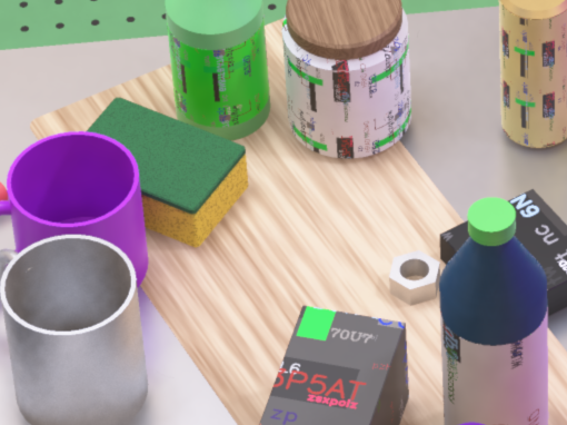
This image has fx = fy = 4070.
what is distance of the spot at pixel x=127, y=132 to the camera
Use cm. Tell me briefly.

I'd estimate 287 centimetres.

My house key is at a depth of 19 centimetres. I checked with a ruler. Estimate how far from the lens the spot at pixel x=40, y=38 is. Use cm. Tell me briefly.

The spot at pixel x=40, y=38 sits about 391 centimetres away.

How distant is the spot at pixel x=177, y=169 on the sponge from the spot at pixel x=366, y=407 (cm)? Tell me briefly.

Looks like 29 centimetres.

